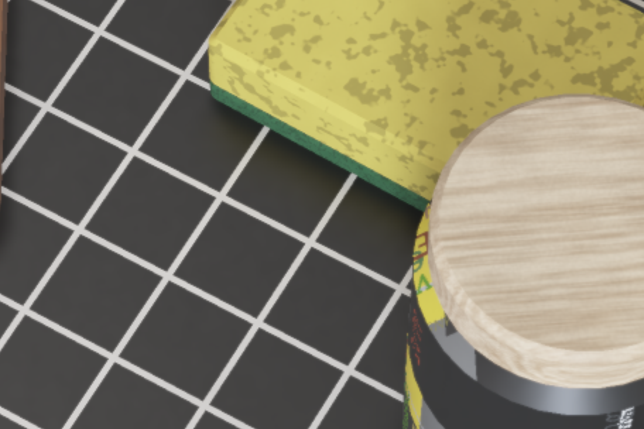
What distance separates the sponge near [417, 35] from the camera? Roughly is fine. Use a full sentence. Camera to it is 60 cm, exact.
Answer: The sponge near [417, 35] has a depth from the camera of 60 cm.
